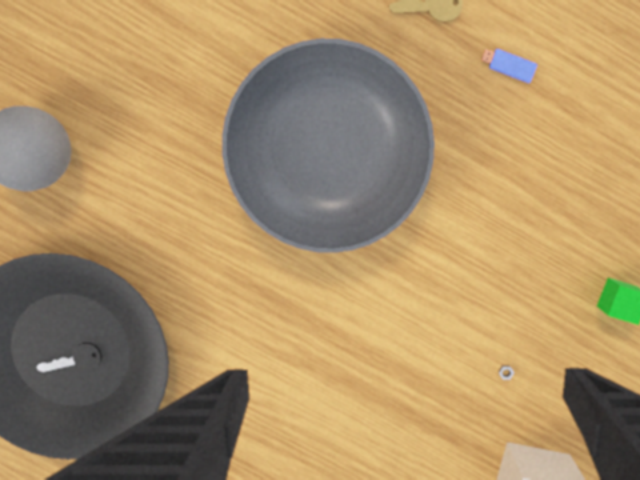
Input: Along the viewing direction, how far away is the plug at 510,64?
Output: 440 millimeters
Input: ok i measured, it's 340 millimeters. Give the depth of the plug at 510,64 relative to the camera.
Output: 340 millimeters
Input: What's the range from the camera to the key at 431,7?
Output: 338 millimeters
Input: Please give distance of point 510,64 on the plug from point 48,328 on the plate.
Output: 299 millimeters
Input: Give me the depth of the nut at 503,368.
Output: 373 millimeters
